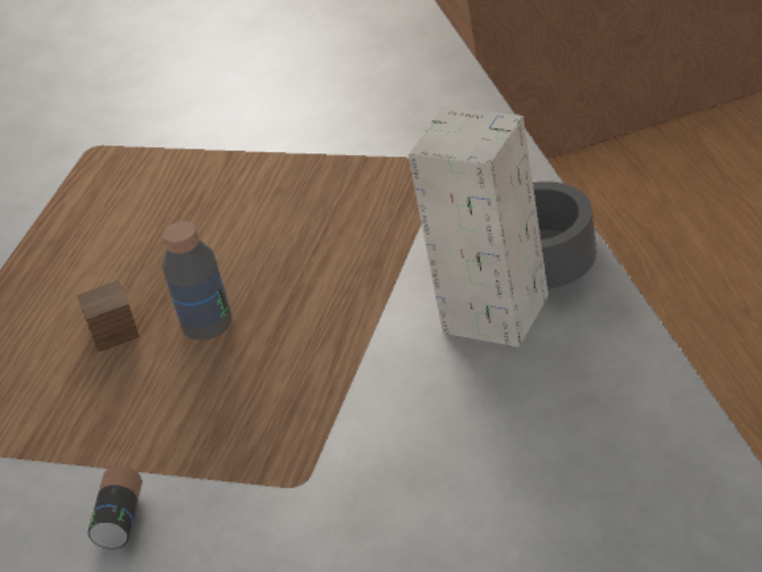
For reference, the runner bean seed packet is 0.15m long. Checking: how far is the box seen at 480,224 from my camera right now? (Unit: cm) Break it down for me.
True span ~ 9.7 cm
Opposite edges: (424, 234), (536, 218)
Span in pixels = sqrt((536 - 424)**2 + (234 - 218)**2) = 113 px
Focal length ~ 1690 px
Distance = focal length * true span / span in pixels = 1690 * 9.7 / 113 = 145.1 cm
